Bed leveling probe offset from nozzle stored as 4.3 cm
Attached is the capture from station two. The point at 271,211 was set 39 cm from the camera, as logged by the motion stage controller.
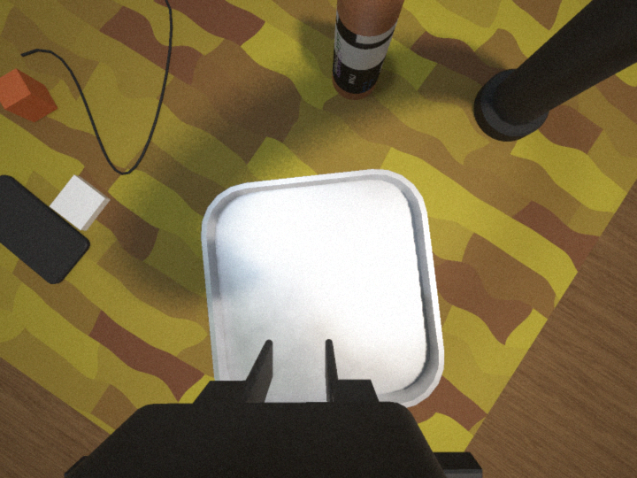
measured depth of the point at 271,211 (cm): 39
